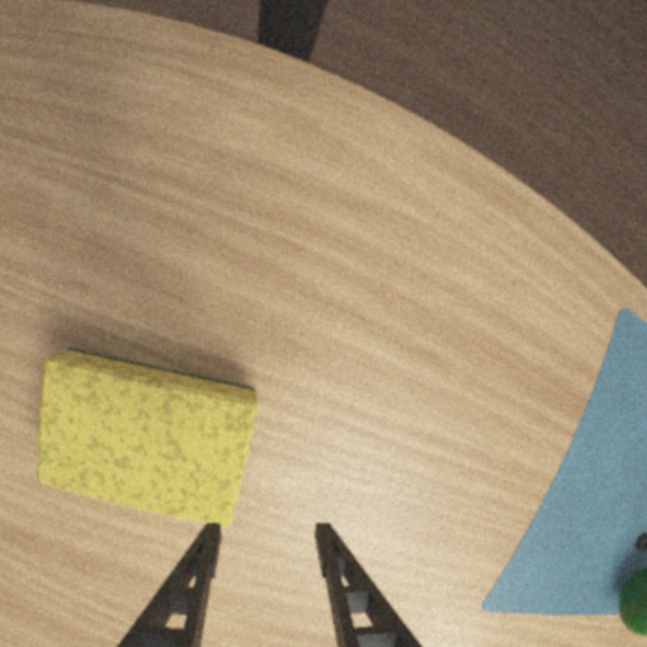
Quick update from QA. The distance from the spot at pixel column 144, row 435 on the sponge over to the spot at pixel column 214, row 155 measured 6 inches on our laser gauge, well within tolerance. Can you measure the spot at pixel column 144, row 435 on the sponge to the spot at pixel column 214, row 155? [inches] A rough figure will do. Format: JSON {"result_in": 6}
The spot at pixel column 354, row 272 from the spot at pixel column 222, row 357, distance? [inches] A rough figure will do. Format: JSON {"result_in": 3}
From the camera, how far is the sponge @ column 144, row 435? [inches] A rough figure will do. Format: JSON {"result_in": 8}
